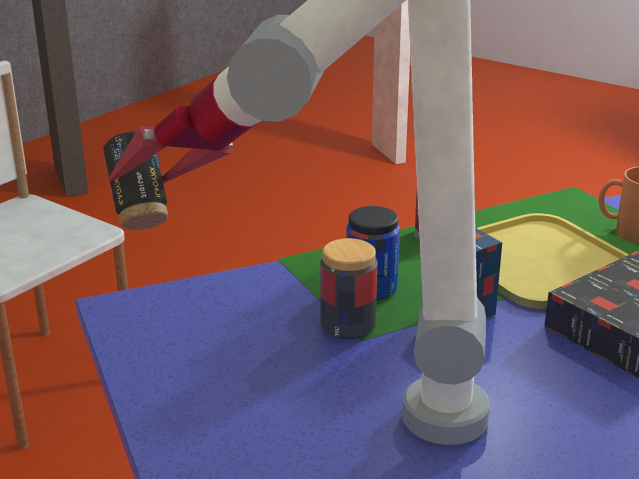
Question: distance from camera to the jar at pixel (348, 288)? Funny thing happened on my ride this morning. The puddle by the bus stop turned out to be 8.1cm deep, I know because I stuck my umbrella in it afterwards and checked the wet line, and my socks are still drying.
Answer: 138.5cm

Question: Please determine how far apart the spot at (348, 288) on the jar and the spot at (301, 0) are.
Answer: 456.7cm

